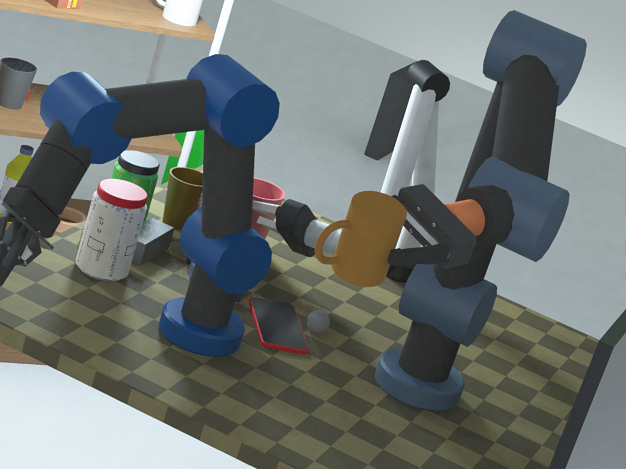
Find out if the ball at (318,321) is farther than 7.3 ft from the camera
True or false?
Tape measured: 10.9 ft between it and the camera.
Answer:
true
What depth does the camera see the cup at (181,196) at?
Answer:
It's 11.7 ft away.
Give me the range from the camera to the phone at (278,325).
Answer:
10.8 ft from the camera.
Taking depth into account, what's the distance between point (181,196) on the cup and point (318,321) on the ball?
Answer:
I get 1.4 ft.
